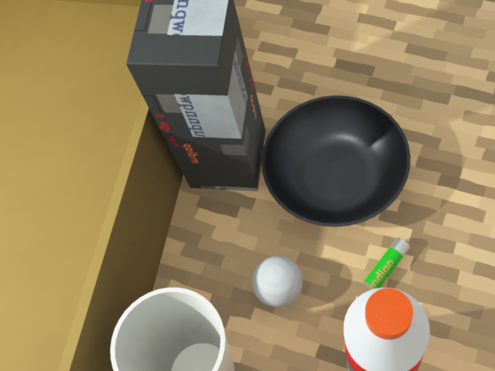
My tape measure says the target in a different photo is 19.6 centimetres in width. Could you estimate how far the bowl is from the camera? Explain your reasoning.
Actual size ~ 13.1 cm
Edges: (262, 157), (409, 164)
Size in the image = sqrt((409 - 262)**2 + (164 - 157)**2) = 147 px
Focal length ~ 690 px
Distance = focal length * actual size / size in the image = 690 * 13.1 / 147 = 61.5 cm
